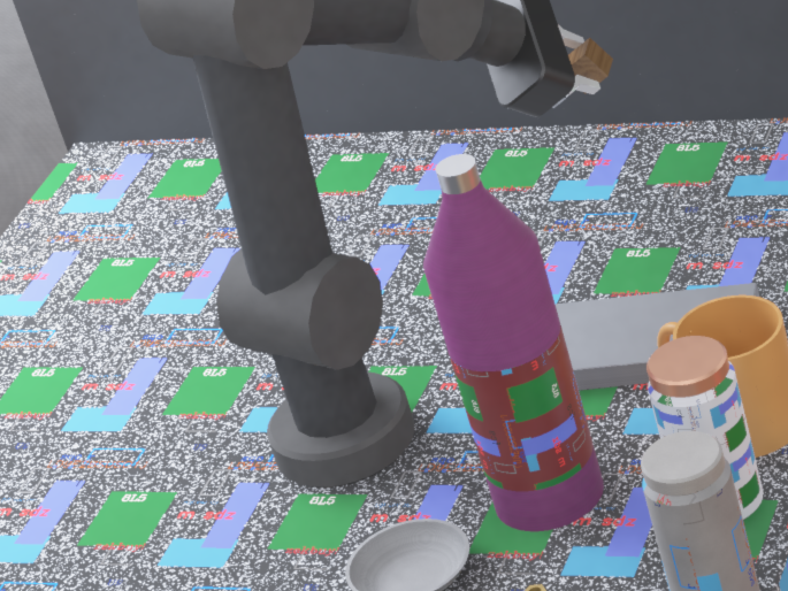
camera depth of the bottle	2.11 meters.
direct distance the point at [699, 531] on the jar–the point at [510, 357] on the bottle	0.21 meters.
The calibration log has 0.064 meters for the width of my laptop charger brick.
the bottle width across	0.09 meters.
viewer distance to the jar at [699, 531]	2 meters.
